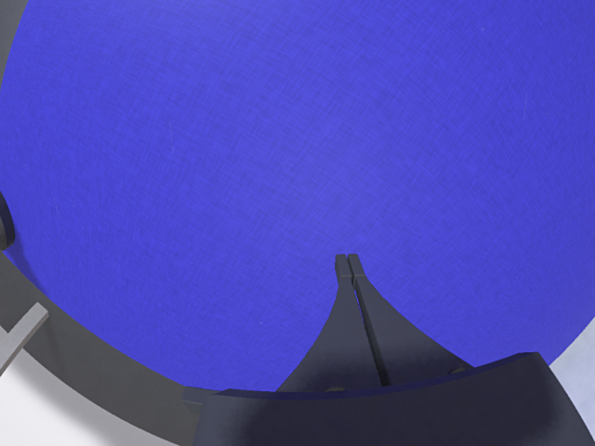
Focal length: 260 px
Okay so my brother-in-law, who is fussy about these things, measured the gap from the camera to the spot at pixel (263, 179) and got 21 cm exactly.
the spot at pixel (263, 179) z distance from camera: 21 cm
